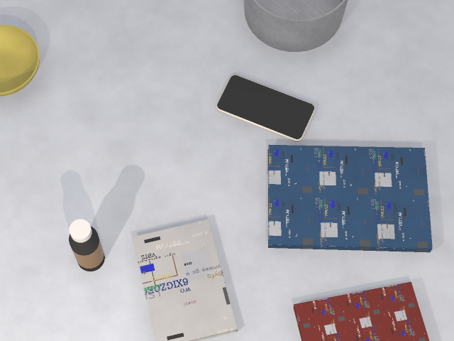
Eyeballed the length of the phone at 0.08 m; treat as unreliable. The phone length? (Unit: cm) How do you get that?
Depth ≈ 145.6 cm
Opposite edges: (222, 91), (308, 124)
Size in the image = √((308 - 222)² + (124 - 91)²) = 92 px
Focal length ≈ 920 px
True size = depth × size in the image / focal length = 145.6 × 92 / 920 = 14.6 cm
